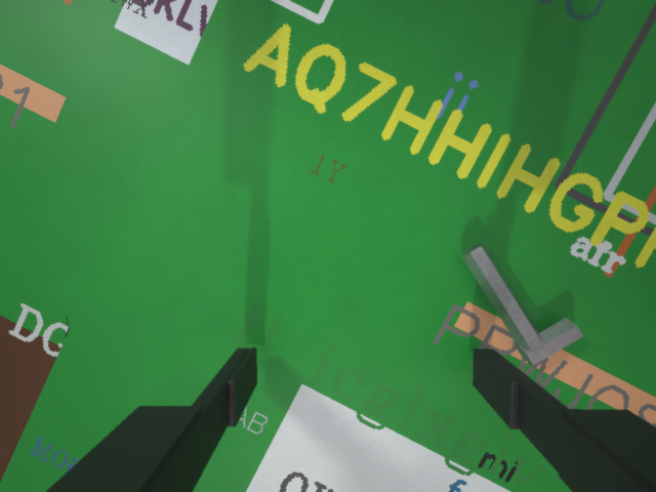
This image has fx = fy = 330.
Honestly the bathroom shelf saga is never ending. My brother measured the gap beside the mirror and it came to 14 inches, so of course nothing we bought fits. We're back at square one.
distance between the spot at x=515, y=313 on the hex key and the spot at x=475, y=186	1.9 inches
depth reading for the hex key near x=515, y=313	4.5 inches
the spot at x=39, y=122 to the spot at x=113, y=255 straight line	2.3 inches
